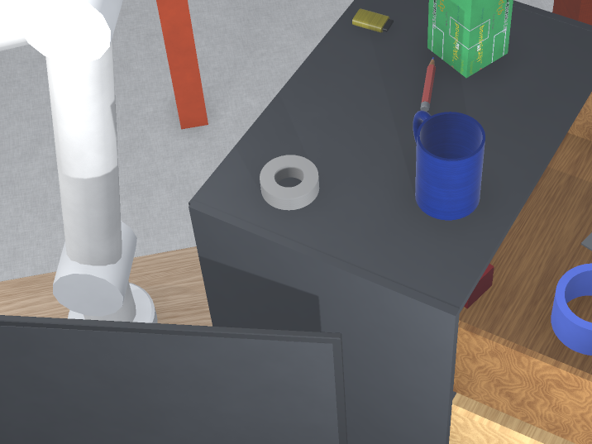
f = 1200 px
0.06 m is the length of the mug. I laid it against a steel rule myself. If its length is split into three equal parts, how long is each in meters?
That would be 0.02 m.

